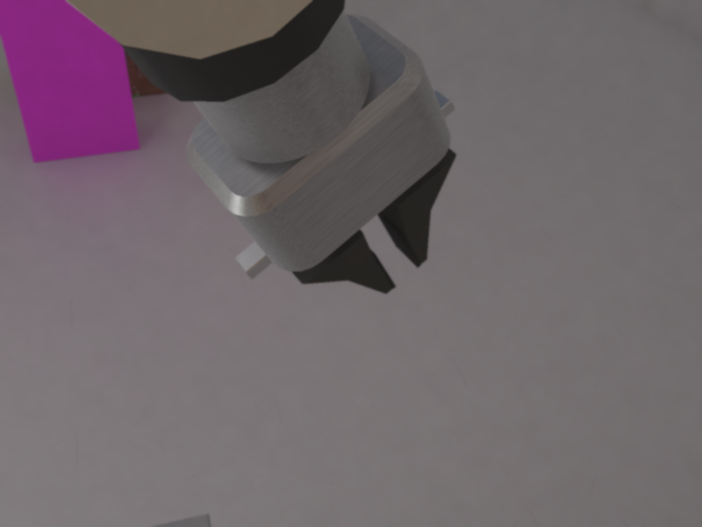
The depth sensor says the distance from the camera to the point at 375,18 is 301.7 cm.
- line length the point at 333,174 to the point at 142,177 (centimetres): 200.4
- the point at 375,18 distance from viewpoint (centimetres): 301.7
